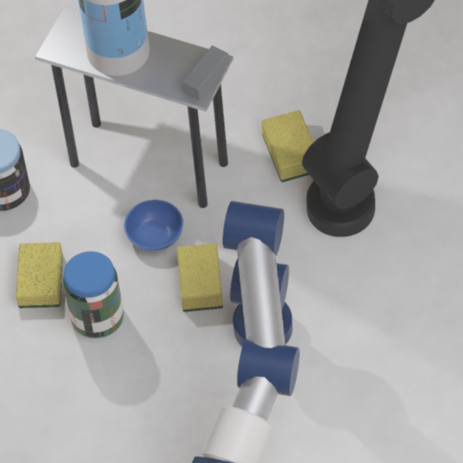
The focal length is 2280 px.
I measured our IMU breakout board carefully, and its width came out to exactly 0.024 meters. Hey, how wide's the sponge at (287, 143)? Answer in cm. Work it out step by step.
Depth ≈ 337.9 cm
Opposite edges: (269, 154), (311, 137)
Span in pixels = √((311 − 269)² + (154 − 137)²) = 45 px
Actual span = depth × span in pixels / focal length = 337.9 × 45 / 2280 = 6.7 cm
